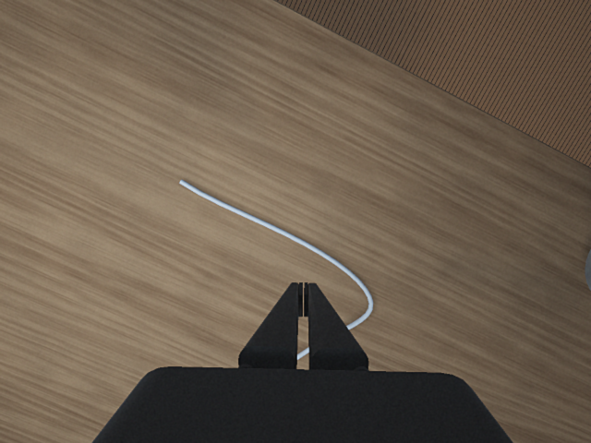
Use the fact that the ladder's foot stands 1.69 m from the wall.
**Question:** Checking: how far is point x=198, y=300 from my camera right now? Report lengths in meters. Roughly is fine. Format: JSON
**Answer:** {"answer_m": 0.28}

